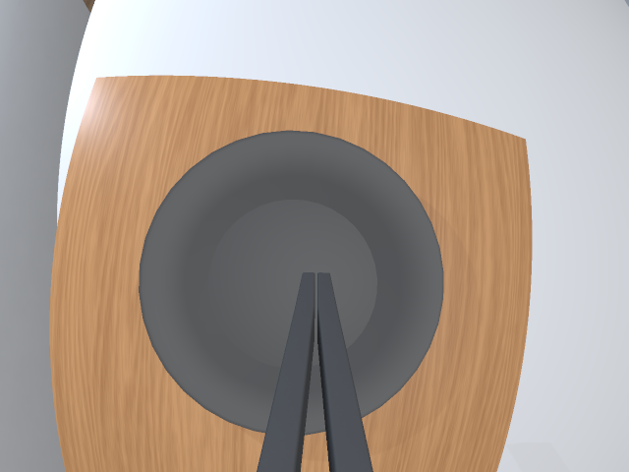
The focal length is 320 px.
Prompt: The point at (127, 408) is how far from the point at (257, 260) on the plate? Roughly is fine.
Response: around 16 cm

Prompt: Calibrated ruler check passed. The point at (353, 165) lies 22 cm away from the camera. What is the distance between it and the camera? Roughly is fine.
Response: 22 cm

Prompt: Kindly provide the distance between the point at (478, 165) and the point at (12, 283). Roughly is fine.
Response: around 72 cm

